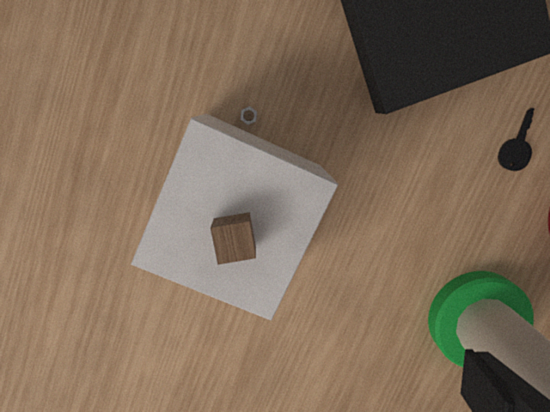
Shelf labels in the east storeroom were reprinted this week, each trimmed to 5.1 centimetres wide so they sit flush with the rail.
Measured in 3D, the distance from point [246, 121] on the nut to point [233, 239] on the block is 12.7 centimetres.
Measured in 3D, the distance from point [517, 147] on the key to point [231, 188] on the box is 25.4 centimetres.
